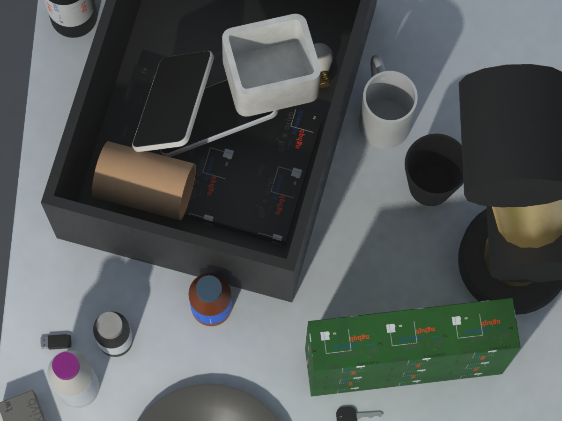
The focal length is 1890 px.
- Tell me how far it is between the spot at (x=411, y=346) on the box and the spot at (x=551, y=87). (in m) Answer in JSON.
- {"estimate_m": 0.44}
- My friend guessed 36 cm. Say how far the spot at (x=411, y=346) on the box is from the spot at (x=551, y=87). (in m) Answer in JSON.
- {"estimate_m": 0.44}
